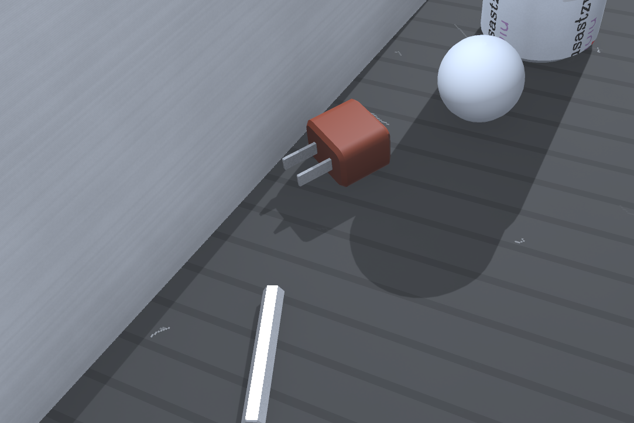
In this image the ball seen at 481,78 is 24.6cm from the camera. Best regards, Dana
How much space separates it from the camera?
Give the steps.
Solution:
Distance ~ 24.6 cm (given)
No estimate is needed, so the answer is 24.6 cm.
